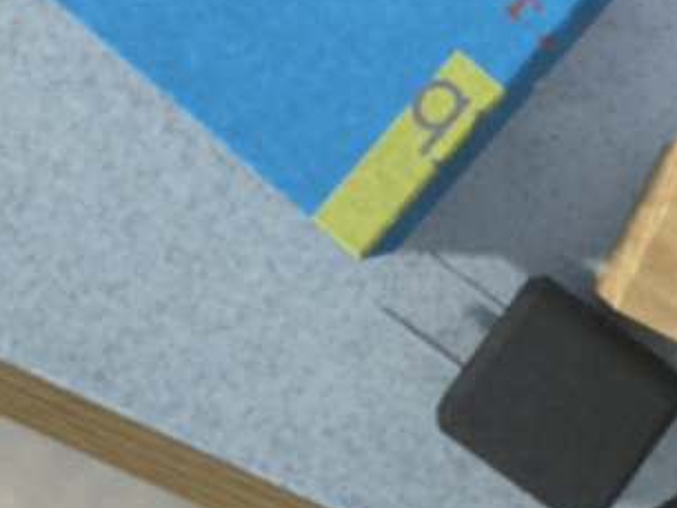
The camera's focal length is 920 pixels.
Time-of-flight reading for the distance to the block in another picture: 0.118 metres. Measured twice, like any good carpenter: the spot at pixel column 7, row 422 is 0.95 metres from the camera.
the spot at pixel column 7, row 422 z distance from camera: 0.95 metres
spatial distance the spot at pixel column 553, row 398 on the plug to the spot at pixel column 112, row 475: 0.826 metres
